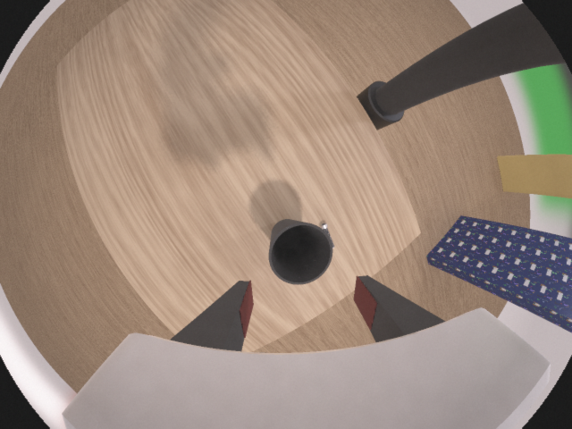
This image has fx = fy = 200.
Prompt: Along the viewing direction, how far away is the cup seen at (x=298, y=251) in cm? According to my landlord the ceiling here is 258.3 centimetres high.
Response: 30.2

